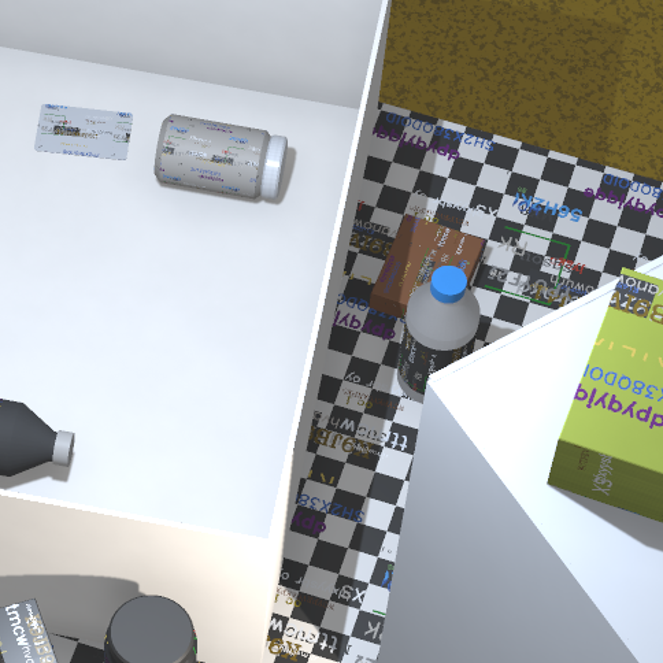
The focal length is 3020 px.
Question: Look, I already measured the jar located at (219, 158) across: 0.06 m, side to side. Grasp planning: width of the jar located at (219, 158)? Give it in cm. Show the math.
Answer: Real size ≈ 6.0 cm, as given
Answer: 6.0 cm
